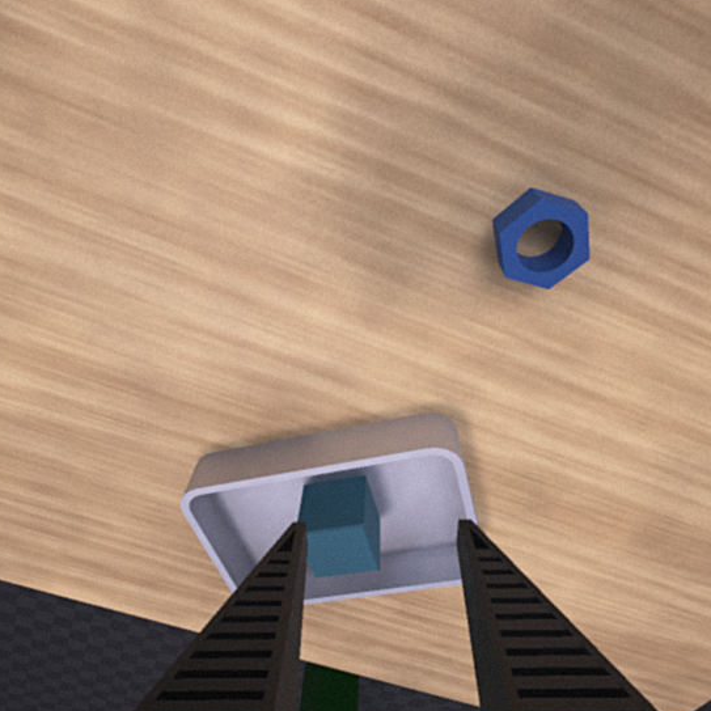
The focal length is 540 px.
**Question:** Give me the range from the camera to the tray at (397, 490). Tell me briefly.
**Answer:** Looks like 23.6 cm.

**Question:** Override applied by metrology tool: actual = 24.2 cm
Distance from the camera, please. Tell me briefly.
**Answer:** 24.2 cm, going by the figure you gave.

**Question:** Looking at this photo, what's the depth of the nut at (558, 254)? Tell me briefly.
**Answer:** The depth is 17.8 cm.

